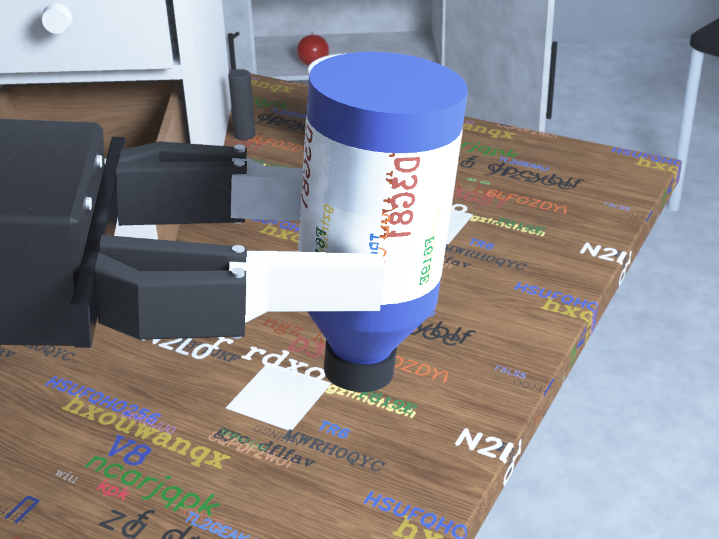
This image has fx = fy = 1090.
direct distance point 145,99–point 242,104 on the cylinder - 13.8 centimeters.
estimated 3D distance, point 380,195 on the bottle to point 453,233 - 71.7 centimeters.
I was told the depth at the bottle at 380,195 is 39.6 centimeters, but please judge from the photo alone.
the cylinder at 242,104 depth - 125.4 centimeters.
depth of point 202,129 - 111.4 centimeters.
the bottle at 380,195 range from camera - 38.8 centimeters.
